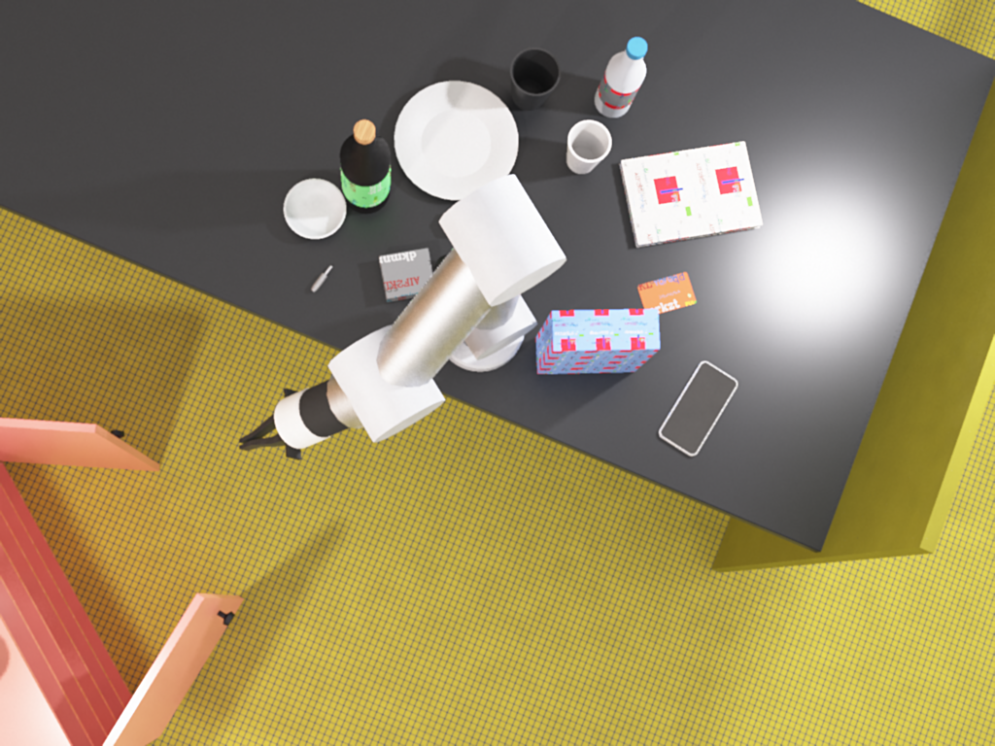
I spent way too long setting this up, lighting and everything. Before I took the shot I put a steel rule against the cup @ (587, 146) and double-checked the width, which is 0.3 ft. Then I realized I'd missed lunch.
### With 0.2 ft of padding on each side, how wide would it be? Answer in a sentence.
That would be 0.7 ft.

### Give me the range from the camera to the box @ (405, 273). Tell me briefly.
8.3 ft from the camera.

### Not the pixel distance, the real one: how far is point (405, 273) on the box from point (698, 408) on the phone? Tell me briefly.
Straight line: 1.9 ft.

